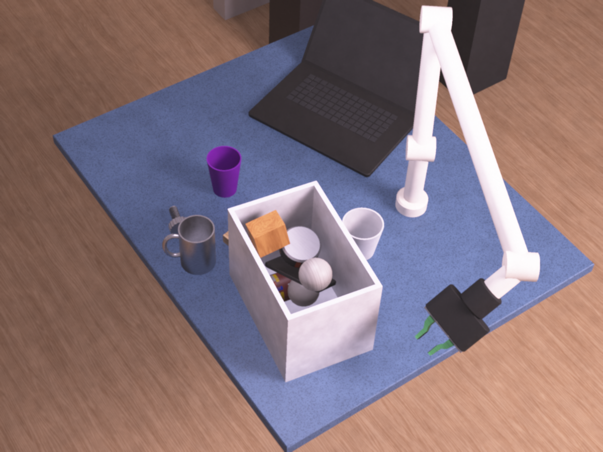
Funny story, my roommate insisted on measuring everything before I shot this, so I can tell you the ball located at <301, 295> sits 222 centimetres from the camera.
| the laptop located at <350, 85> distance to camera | 275 centimetres |
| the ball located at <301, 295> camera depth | 222 centimetres |
